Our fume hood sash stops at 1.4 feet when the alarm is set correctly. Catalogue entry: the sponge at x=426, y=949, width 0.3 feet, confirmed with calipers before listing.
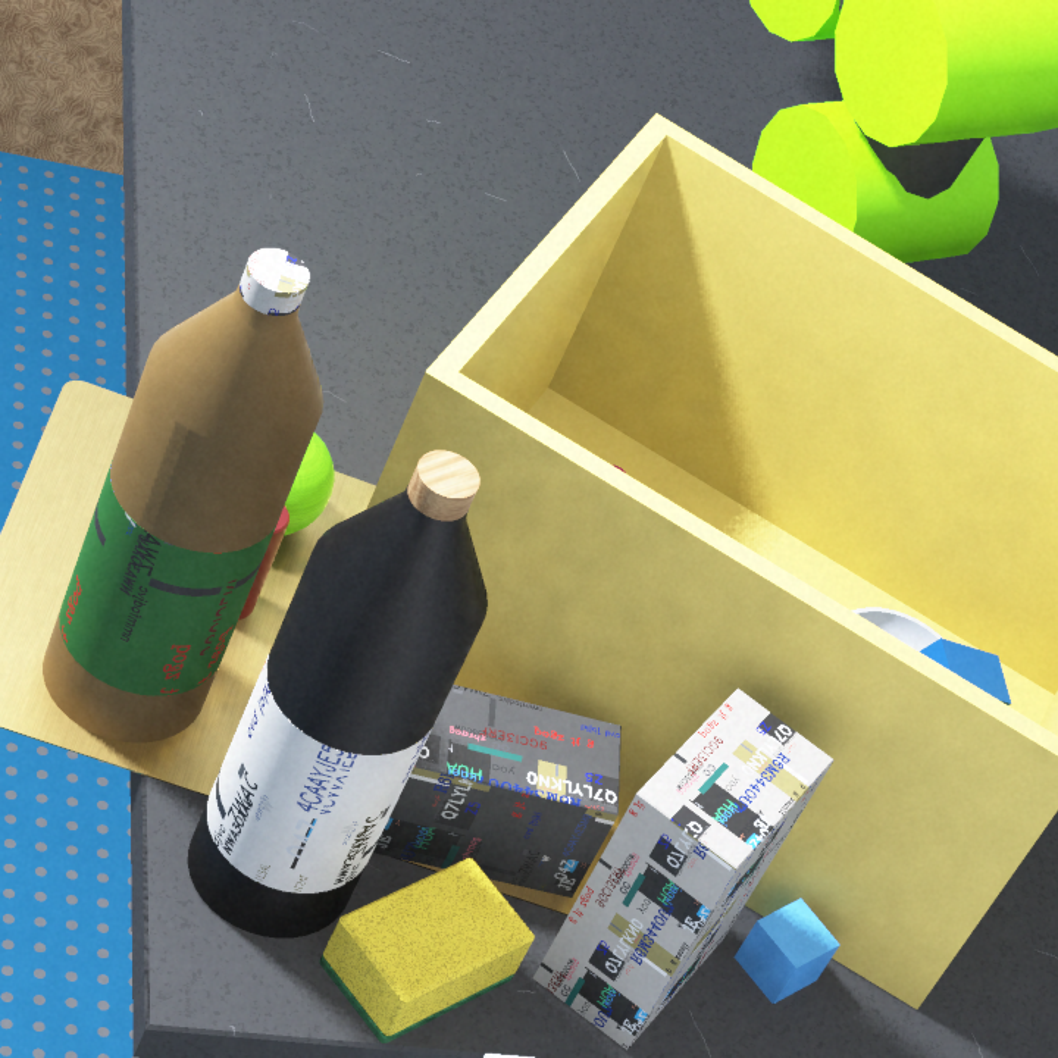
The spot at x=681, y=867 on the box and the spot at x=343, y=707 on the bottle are 0.9 feet apart.
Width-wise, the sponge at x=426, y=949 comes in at 0.3 feet.
